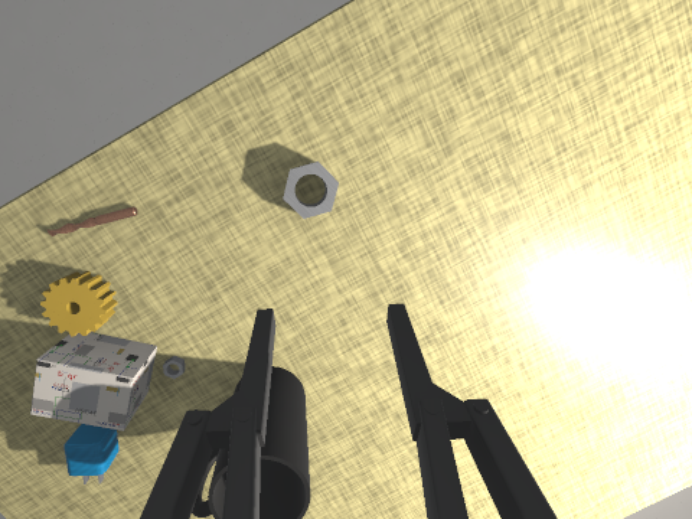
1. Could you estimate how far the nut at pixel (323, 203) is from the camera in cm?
About 29.2 cm.
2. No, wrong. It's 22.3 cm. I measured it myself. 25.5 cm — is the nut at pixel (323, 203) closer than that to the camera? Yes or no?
Yes.
